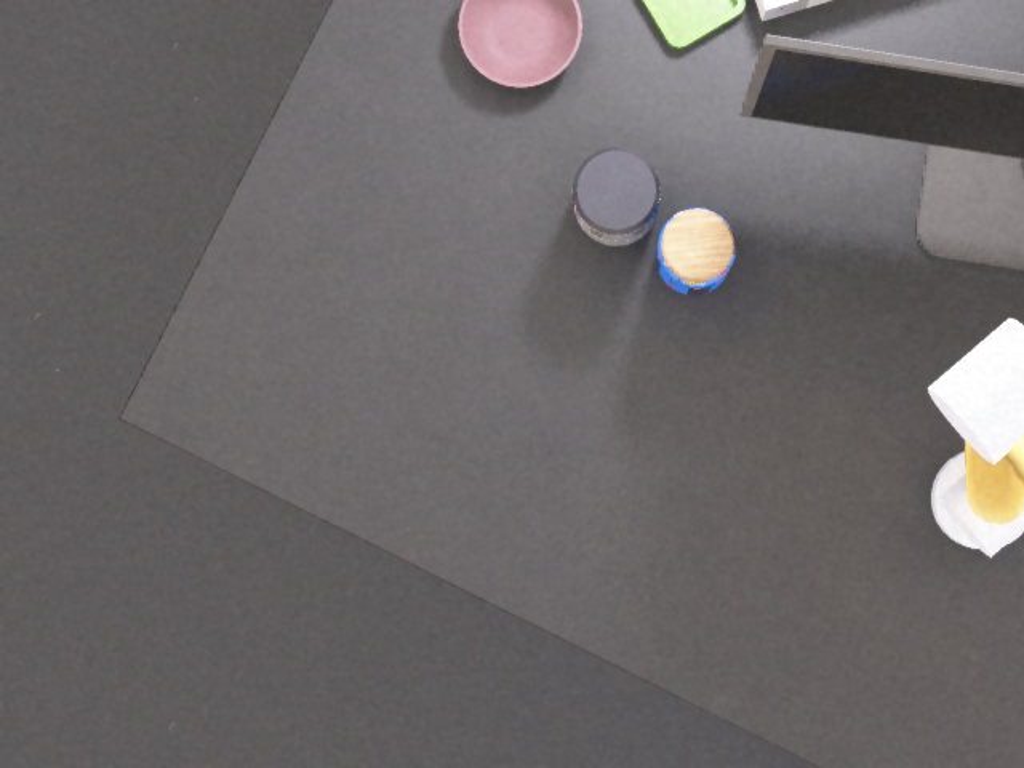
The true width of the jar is 0.06 m.
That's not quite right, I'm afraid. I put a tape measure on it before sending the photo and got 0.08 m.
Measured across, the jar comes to 0.08 m.
